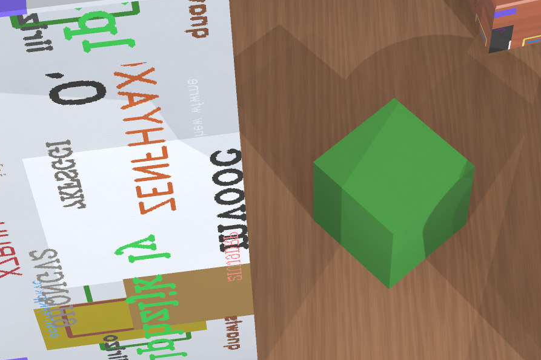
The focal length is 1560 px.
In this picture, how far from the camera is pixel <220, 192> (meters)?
0.435 metres
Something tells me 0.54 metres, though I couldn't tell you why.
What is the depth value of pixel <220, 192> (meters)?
0.435 metres
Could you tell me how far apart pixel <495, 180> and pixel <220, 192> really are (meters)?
0.17 metres
